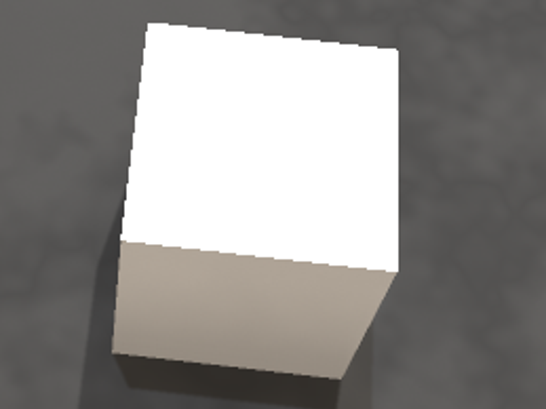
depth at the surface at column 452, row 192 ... 29.6 cm
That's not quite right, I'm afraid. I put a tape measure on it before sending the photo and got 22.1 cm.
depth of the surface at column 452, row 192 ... 22.1 cm
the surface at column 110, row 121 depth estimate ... 21.8 cm
